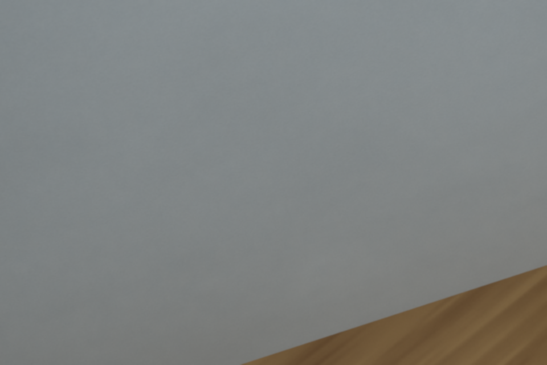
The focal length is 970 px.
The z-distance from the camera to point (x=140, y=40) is 0.176 meters.
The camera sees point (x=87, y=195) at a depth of 0.215 meters.
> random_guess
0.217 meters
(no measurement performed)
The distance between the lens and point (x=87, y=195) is 0.215 meters.
